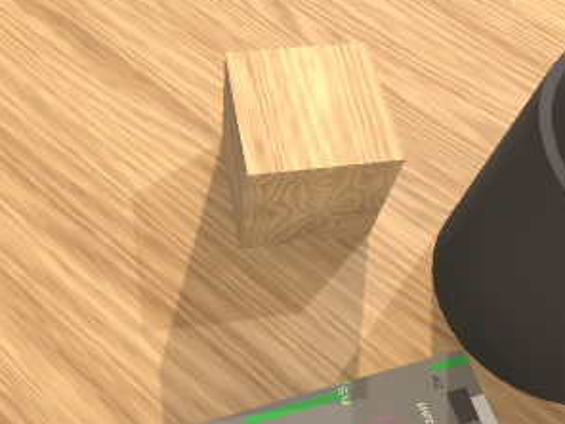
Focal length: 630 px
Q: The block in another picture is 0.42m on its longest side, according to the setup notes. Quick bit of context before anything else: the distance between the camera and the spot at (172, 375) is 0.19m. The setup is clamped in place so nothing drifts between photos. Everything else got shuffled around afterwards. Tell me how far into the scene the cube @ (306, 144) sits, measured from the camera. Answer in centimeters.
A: 18.2 cm.
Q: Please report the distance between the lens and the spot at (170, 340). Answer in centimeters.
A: It's 19.5 cm away.
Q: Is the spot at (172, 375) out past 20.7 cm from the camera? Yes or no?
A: No.
